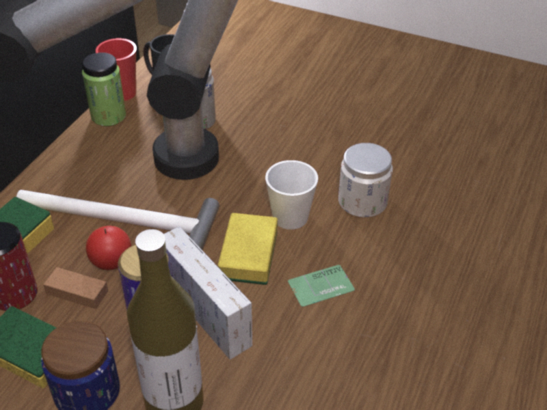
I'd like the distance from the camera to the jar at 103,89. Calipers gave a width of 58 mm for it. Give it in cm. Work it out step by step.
Actual span ≈ 5.8 cm (from the question)
Opposite edges: (86, 92), (121, 86)
Span in the image = √((121 - 86)² + (92 - 86)²) = 36 px
Focal length ≈ 780 px
Distance = focal length · actual span / span in the image = 780 · 5.8 / 36 = 125.7 cm
